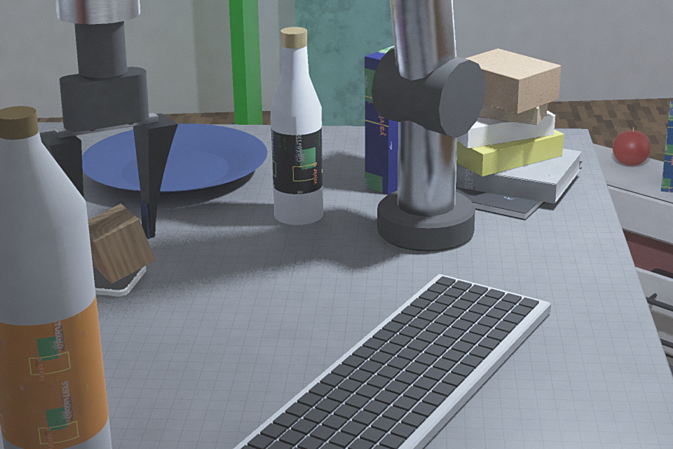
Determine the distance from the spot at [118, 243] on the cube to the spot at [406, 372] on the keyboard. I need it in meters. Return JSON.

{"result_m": 0.289}

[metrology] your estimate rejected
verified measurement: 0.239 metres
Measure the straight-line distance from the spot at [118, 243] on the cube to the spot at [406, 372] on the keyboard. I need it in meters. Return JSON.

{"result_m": 0.239}

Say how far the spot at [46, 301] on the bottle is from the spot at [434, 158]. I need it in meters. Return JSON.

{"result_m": 0.469}

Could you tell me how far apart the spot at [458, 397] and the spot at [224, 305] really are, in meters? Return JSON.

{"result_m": 0.252}

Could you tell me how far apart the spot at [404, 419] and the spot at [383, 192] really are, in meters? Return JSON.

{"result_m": 0.443}

